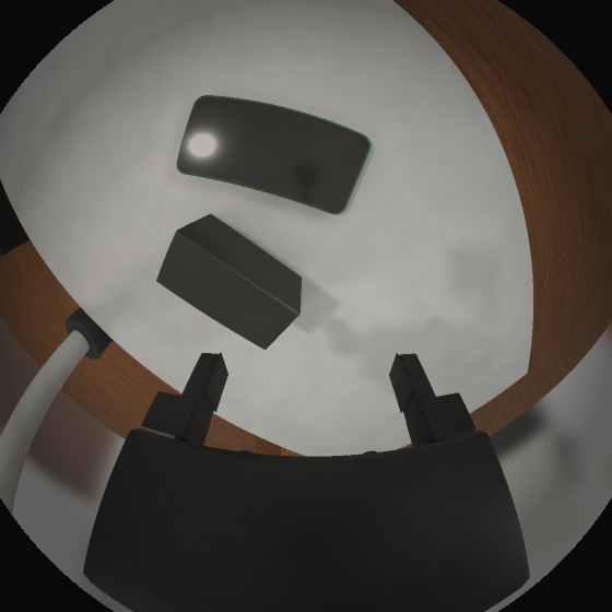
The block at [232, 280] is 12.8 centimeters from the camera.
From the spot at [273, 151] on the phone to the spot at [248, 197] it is 4 centimeters.
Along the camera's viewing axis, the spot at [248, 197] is 15.2 centimeters out.
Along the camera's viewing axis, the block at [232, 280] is 12.8 centimeters out.
